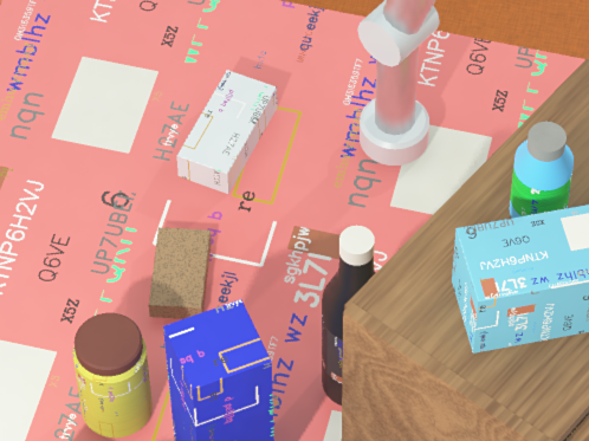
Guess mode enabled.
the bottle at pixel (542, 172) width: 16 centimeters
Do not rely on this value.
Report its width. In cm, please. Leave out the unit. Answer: 5
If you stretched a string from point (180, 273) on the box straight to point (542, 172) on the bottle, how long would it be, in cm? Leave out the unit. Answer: 51
